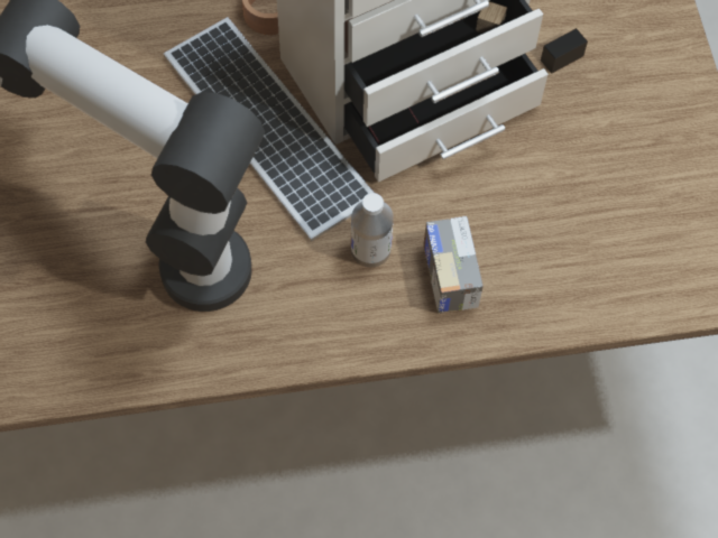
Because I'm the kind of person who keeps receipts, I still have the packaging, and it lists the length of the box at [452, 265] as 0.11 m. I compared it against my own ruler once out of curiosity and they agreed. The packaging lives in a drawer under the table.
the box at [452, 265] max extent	0.11 m
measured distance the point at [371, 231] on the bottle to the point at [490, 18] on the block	0.32 m
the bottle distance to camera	1.58 m
